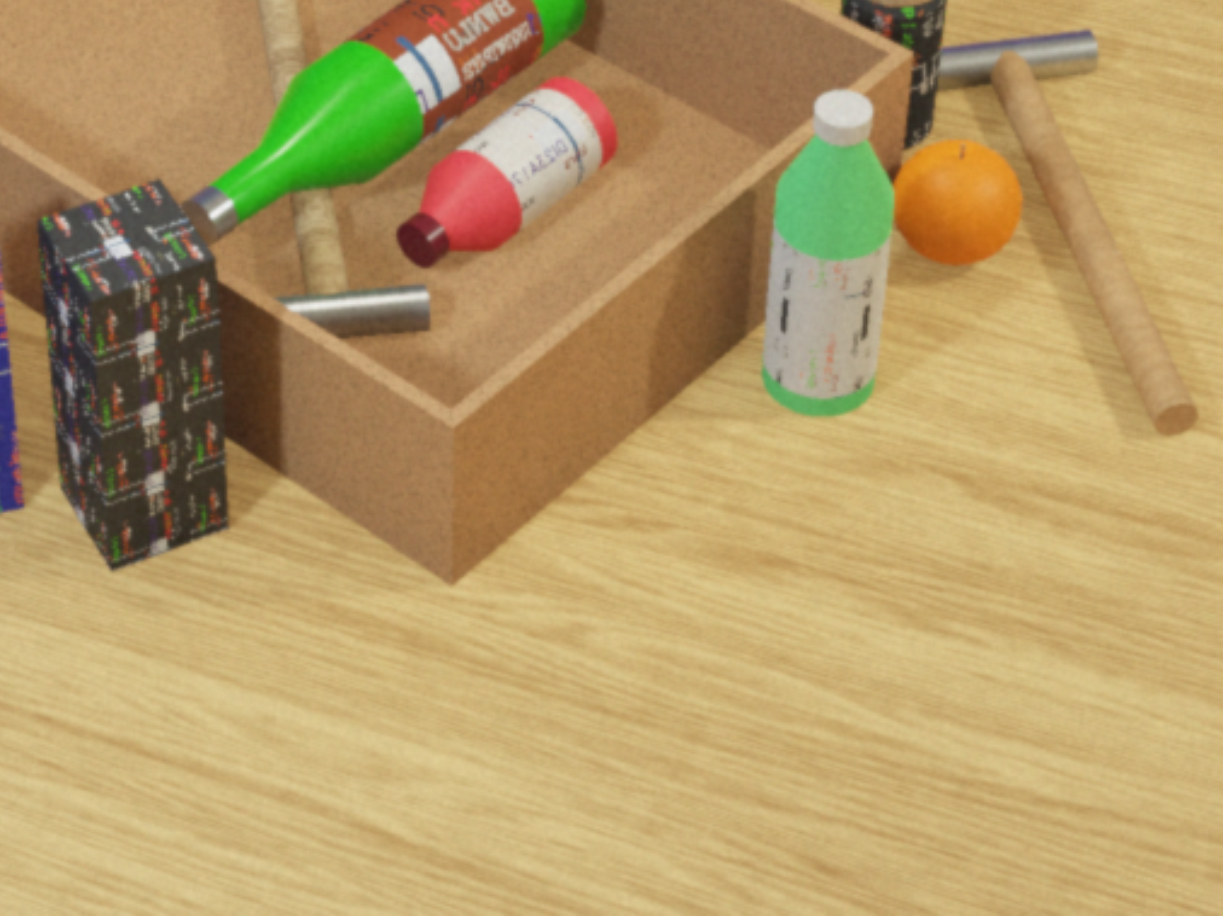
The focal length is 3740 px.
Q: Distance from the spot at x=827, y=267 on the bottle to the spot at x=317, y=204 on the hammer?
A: 1.1 ft.
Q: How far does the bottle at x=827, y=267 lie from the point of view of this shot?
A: 6.6 ft.
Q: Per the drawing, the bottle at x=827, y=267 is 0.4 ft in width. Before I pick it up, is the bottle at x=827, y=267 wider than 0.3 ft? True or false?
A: True.
